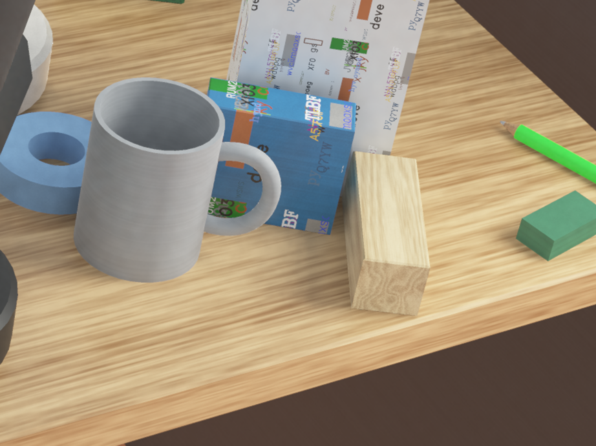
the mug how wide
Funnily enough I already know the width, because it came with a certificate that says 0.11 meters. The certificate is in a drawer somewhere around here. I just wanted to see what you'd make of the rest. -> 0.11 meters
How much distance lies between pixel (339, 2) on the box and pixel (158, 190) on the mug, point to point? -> 0.16 meters
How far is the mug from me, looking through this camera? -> 1.28 meters
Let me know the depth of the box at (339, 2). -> 1.34 meters
